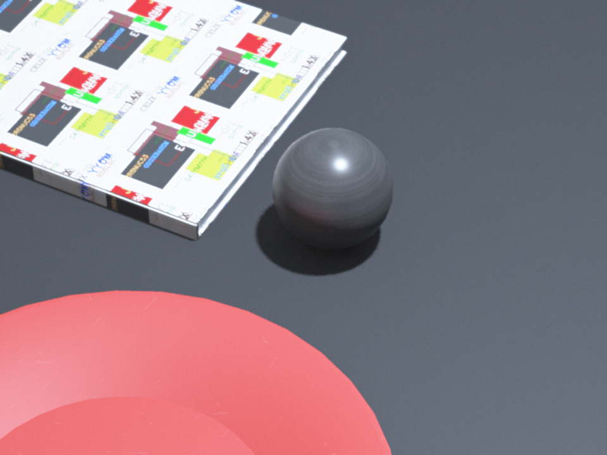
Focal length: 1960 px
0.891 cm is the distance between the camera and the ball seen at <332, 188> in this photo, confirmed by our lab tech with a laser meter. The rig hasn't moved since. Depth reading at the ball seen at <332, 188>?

0.891 cm can't be right. It looks like about 0.891 metres.

